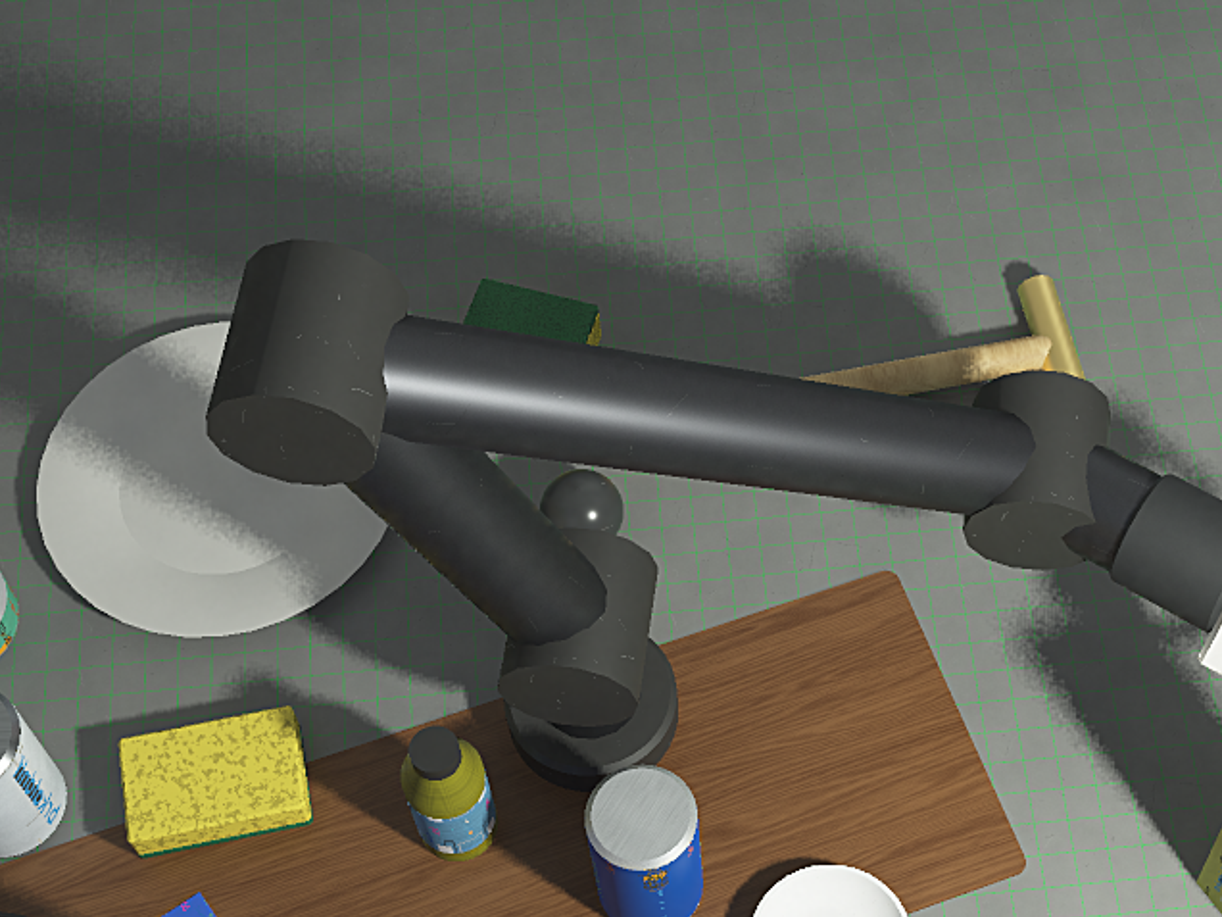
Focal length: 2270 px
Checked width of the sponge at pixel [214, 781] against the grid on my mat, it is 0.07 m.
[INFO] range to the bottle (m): 1.23
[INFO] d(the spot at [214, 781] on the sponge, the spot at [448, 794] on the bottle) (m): 0.16
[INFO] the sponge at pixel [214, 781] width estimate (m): 0.07
